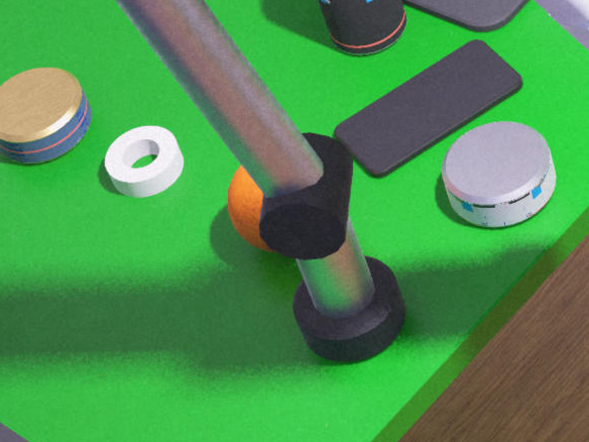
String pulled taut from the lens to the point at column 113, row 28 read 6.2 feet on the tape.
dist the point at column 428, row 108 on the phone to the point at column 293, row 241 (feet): 0.8
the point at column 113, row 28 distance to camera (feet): 6.2
